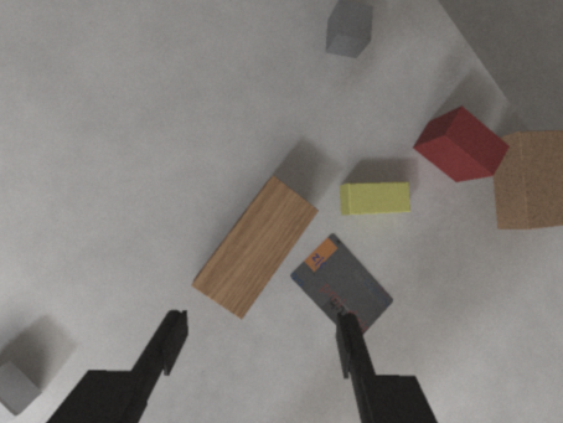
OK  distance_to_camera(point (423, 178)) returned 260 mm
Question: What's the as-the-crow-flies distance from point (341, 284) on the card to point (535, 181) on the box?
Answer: 164 mm

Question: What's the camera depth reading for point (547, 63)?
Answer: 983 mm

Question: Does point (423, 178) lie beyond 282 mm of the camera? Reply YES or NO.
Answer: NO

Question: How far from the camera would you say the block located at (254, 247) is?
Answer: 206 mm

